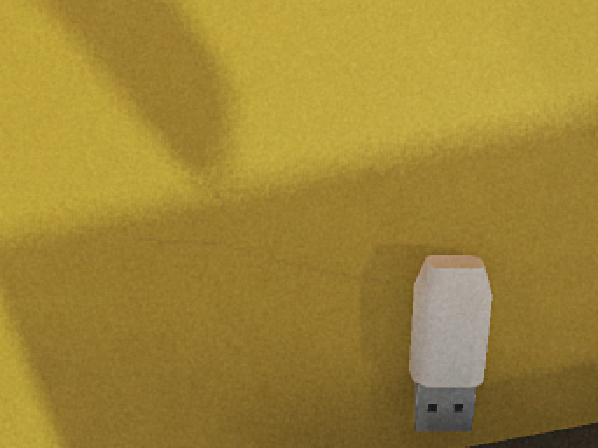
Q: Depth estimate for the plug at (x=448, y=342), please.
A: around 13.6 cm
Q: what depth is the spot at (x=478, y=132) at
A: around 13.5 cm
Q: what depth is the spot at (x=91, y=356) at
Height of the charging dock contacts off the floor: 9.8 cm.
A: around 14.9 cm
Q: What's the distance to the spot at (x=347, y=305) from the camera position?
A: around 14.5 cm
